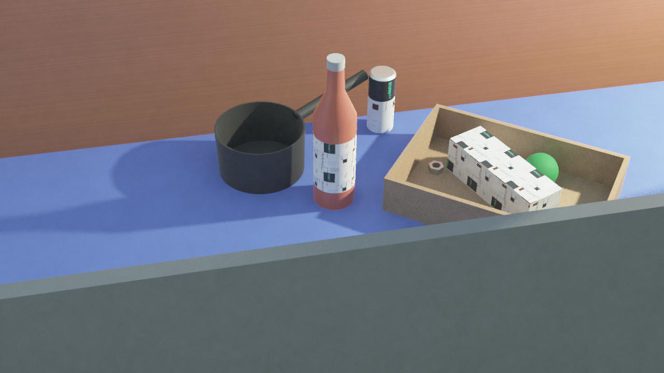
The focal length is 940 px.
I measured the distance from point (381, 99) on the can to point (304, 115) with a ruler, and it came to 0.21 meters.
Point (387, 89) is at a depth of 2.43 meters.
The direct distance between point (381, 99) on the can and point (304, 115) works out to 0.21 meters.
